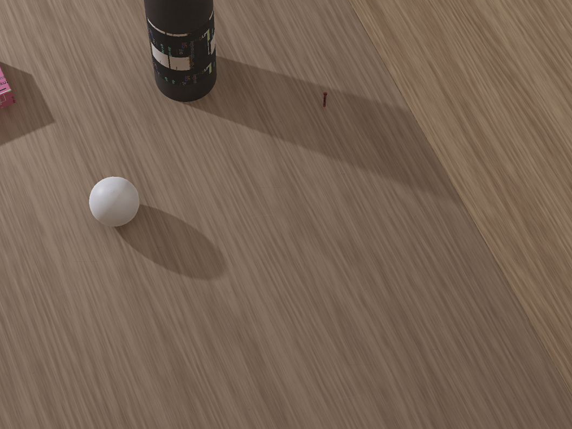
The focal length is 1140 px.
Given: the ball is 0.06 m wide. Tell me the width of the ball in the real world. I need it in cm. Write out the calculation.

Physical size = 6.0 cm (given)
There's nothing to calculate: the width is 6.0 cm.
